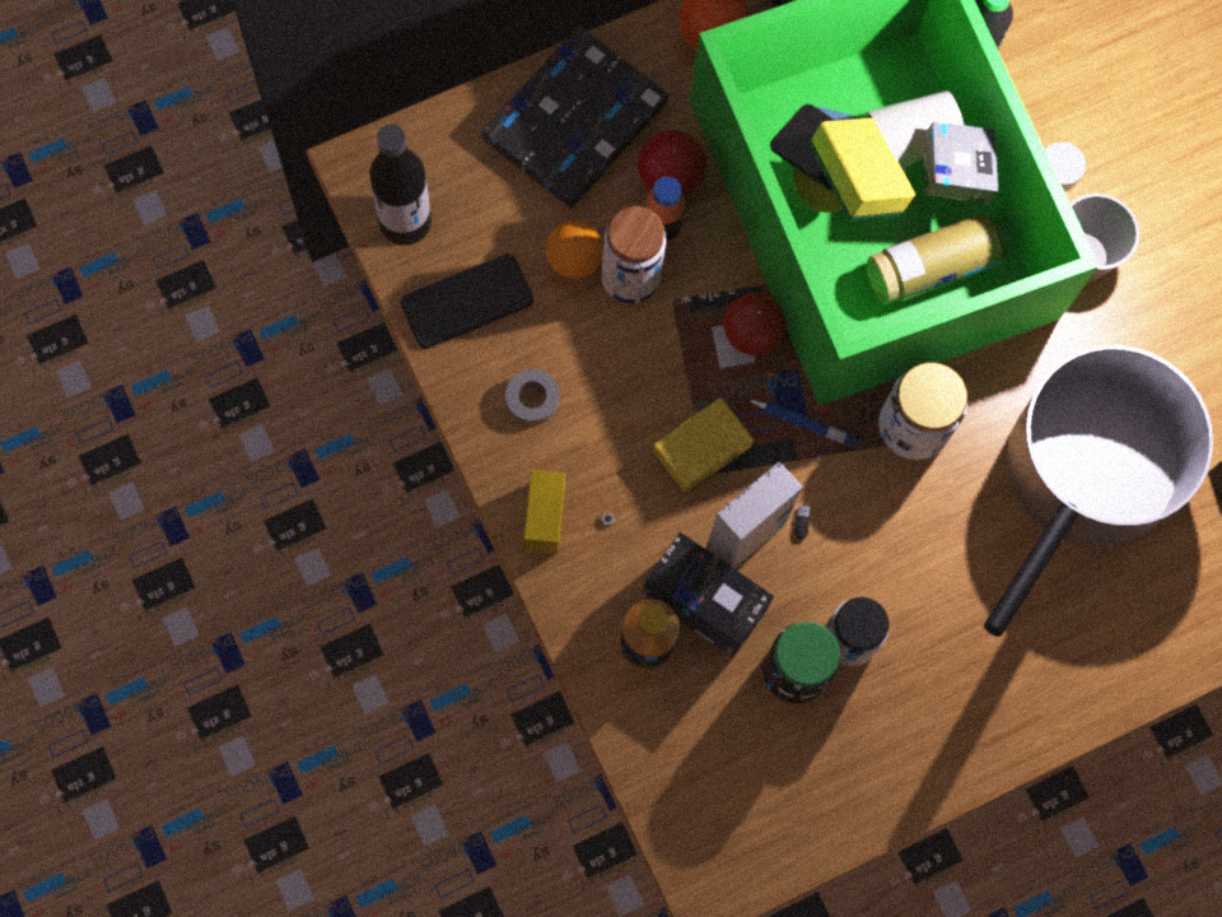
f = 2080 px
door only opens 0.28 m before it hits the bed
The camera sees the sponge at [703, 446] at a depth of 2.29 m.
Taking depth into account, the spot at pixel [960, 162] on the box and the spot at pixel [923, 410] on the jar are 0.28 m apart.
